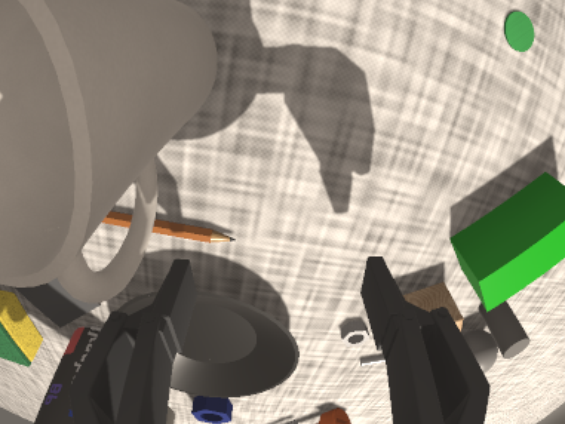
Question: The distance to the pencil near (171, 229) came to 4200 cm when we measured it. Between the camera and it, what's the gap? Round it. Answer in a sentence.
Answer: I think there's been a mix-up: it looks like 17 cm, not 4200 cm.

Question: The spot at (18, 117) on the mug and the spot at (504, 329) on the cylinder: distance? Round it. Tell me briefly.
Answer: About 31 cm, straight-line.

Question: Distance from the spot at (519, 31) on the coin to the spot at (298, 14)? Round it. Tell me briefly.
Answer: Around 12 cm.

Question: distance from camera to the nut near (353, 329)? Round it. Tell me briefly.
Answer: Looks like 21 cm.

